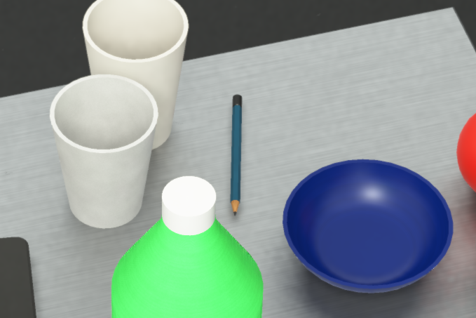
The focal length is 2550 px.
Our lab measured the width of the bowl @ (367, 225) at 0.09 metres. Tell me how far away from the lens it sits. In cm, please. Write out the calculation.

Actual span ~ 9.0 cm (as stated)
Opposite edges: (283, 226), (452, 226)
Span in the image = 452 - 283 = 169 px
Distance = focal length * actual span / span in the image = 2550 * 9.0 / 169 = 135.8 cm
